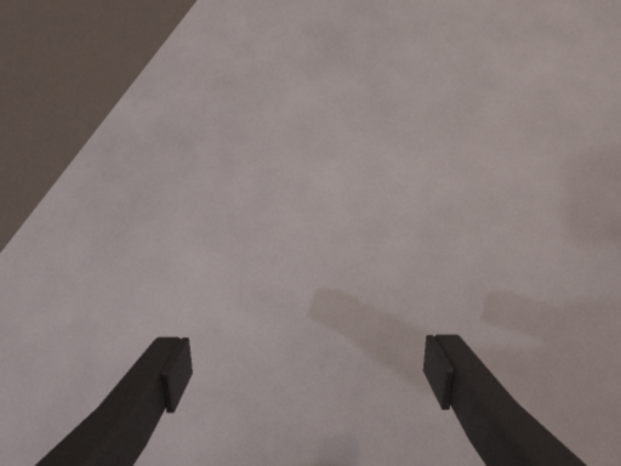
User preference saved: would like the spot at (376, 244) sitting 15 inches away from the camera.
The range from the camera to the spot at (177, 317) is 7.5 inches.
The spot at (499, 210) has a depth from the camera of 7.5 inches.
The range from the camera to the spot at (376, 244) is 7.5 inches.
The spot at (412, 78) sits 8.6 inches from the camera.
